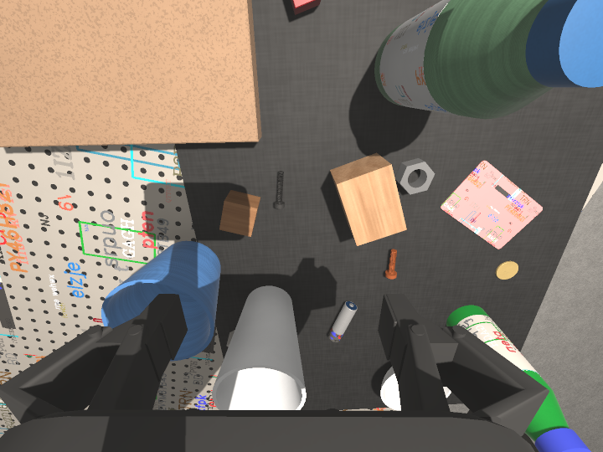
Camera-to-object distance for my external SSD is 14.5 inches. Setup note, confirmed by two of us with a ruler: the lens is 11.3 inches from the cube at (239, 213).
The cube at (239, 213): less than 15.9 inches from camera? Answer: Yep.
